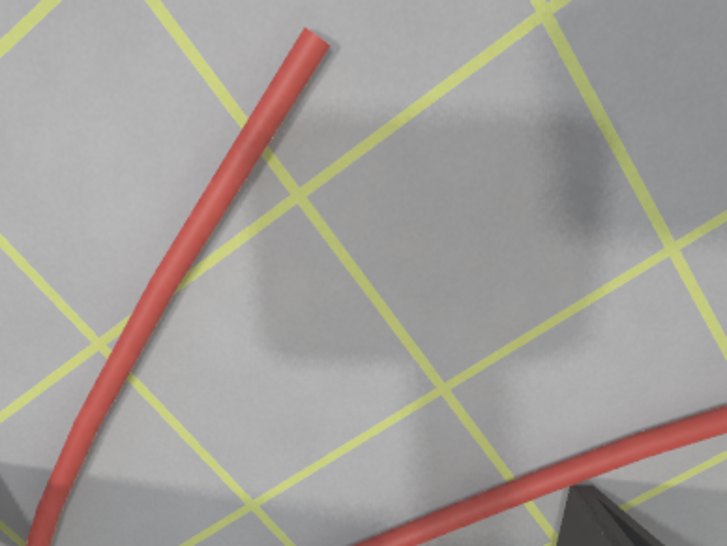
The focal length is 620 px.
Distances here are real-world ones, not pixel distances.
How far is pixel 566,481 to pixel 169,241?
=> Roughly 7.7 cm in a straight line.
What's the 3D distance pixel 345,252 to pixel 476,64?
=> About 3.2 cm, straight-line.
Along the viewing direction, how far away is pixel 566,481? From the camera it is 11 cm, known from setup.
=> It's 11 cm.
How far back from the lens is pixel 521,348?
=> 10.5 cm.
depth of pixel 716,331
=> It's 10.8 cm away.
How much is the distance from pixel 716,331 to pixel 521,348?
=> Straight line: 3.1 cm.
